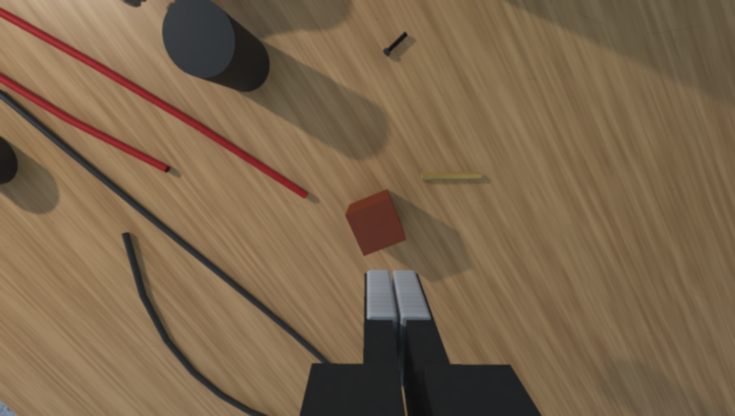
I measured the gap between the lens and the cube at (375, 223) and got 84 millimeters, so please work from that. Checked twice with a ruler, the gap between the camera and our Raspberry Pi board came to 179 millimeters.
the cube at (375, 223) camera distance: 84 millimeters
